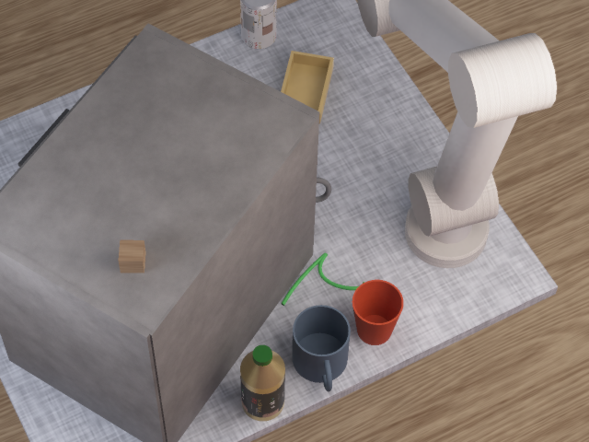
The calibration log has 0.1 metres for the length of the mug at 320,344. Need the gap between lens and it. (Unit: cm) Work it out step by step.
True size = 10.0 cm, as given
Edges: (316, 382), (323, 305)
Size in pixels = √((323 - 316)² + (382 - 305)²) = 77 px
Focal length ≈ 1500 px
Distance = focal length · true size / size in pixels = 1500 · 10.0 / 77 = 194.8 cm
